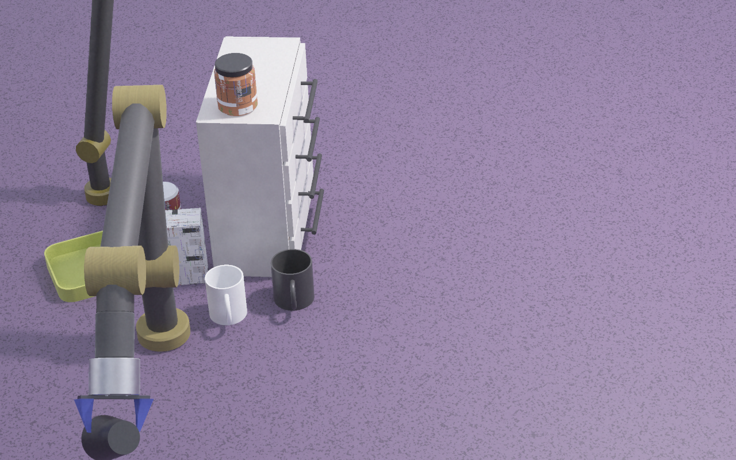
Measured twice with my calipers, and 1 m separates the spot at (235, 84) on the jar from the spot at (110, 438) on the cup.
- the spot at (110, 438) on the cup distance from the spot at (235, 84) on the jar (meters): 1
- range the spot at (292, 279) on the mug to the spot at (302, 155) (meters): 0.3
